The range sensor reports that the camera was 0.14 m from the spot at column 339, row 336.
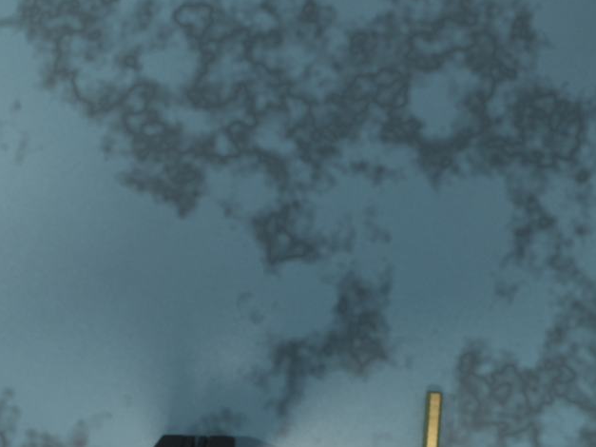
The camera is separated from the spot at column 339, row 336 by 0.14 m.
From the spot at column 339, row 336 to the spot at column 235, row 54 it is 0.058 m.
